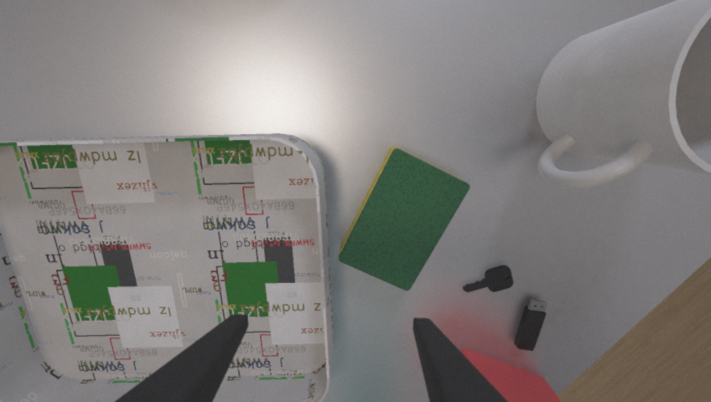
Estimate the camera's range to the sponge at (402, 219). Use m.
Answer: about 0.237 metres
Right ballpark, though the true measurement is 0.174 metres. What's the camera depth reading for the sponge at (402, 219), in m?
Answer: 0.174 metres
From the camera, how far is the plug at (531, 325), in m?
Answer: about 0.205 metres
